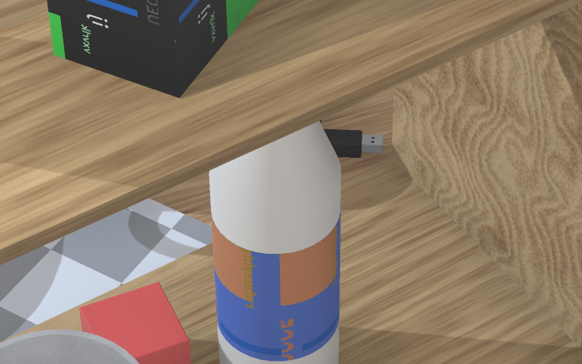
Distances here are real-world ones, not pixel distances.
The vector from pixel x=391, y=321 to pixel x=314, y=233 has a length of 5.5 inches.
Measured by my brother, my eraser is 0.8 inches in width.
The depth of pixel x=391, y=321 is 38.7 inches.
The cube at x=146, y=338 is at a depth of 36.3 inches.
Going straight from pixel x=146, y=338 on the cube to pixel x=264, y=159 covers 5.4 inches.
